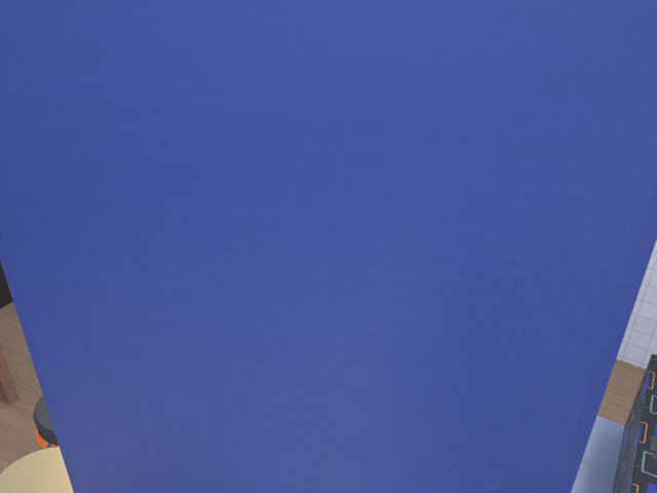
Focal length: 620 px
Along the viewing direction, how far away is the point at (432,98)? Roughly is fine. 0.2 m
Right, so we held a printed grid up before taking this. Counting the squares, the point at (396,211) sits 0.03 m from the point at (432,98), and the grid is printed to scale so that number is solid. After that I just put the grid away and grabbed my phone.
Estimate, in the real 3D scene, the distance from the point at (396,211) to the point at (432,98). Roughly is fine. 0.03 m
